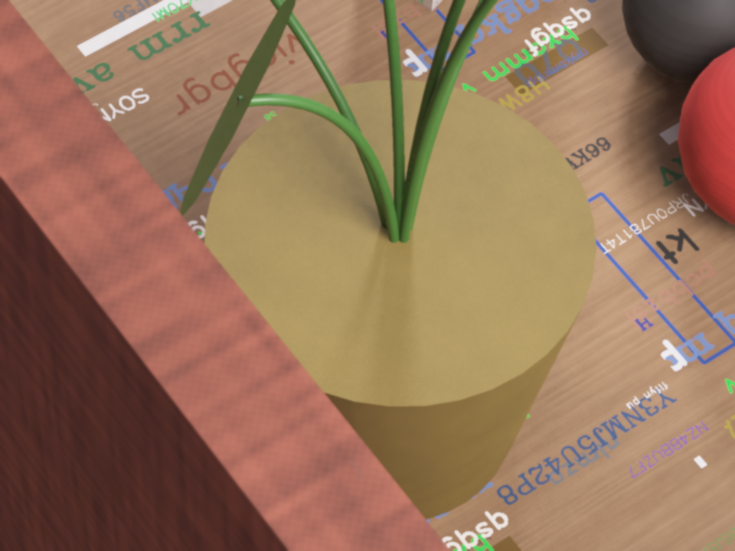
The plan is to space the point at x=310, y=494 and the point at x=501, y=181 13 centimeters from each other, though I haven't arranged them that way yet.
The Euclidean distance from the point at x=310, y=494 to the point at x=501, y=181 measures 58.7 centimeters.
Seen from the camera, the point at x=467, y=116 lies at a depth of 102.9 centimeters.
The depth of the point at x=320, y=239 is 99.8 centimeters.
